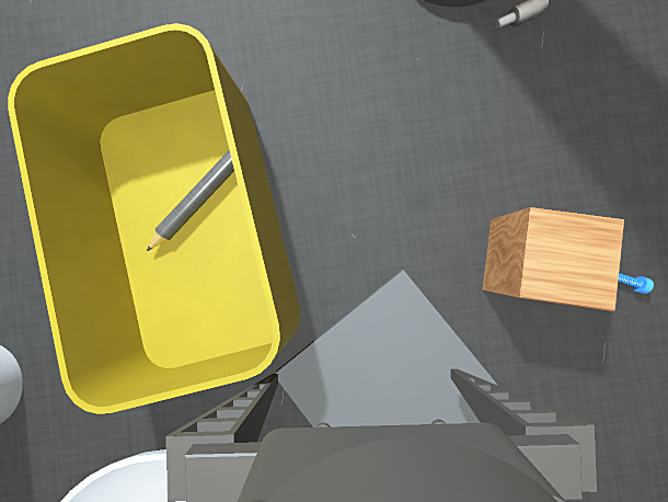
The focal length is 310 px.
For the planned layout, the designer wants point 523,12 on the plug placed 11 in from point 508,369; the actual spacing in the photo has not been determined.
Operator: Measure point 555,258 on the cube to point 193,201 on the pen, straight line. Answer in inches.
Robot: 7.9
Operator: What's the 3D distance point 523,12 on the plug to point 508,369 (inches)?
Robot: 8.6
